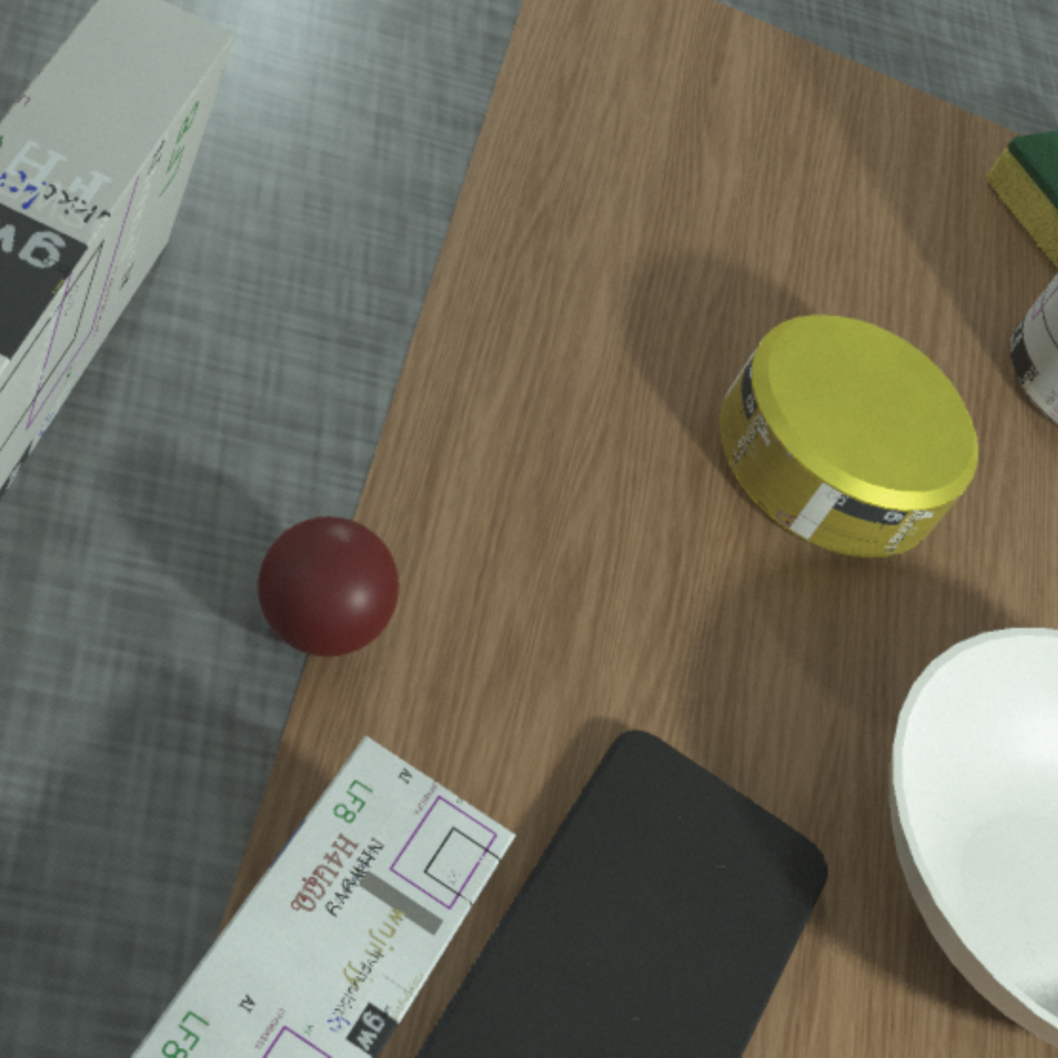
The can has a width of 0.082 metres.
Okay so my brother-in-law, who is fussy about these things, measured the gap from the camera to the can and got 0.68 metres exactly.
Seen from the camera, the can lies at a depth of 0.68 metres.
